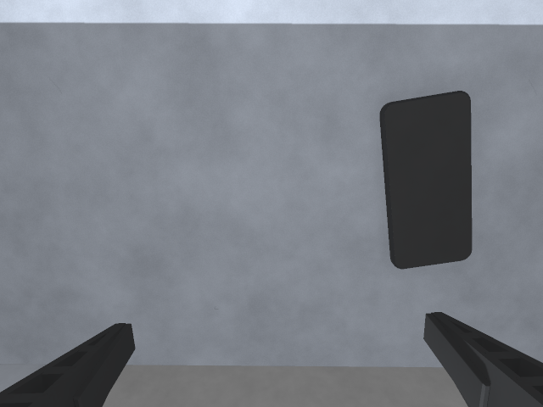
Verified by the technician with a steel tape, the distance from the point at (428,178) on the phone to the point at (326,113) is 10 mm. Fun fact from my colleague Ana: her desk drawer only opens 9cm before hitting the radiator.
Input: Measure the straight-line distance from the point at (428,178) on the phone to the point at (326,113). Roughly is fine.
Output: 10 mm can't be right. It looks like about 10cm.
